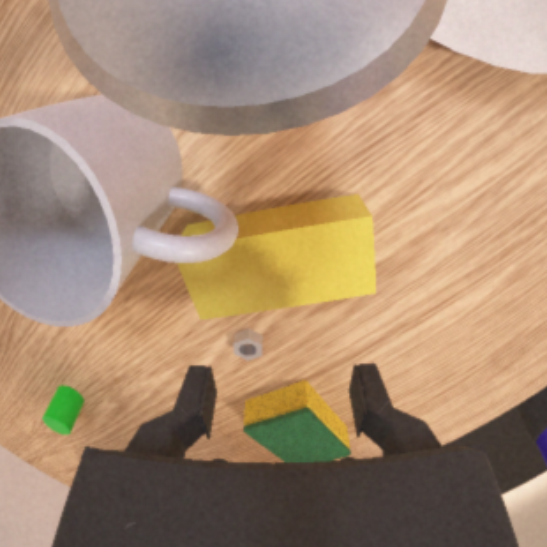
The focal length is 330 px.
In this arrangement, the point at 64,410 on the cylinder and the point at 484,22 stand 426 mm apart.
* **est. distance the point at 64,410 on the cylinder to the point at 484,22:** 426 mm
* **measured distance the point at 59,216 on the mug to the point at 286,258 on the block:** 139 mm
